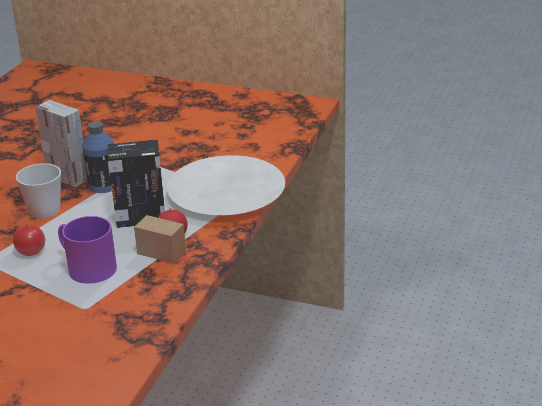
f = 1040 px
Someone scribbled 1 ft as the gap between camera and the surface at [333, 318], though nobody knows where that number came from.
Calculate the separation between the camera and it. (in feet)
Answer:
9.3
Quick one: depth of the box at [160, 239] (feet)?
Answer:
6.4
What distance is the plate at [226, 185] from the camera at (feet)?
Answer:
7.2
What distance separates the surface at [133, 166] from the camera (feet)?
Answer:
6.6
